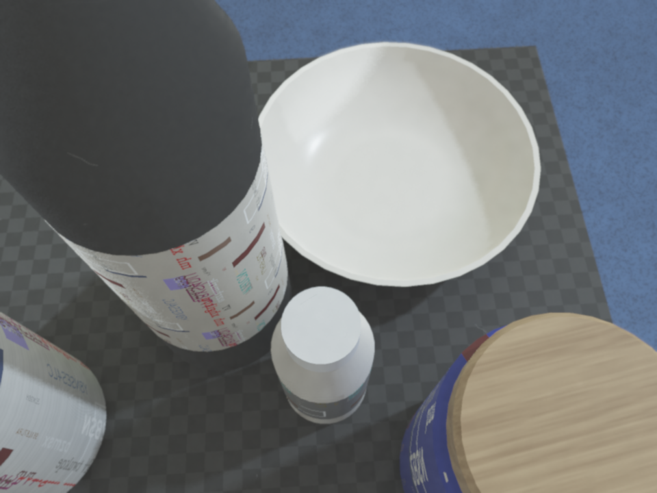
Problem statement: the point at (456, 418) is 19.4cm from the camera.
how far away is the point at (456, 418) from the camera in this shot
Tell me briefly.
Based on your figure, 19.4cm.
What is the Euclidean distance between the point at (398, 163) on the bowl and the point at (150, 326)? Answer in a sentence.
I get 20.5cm.
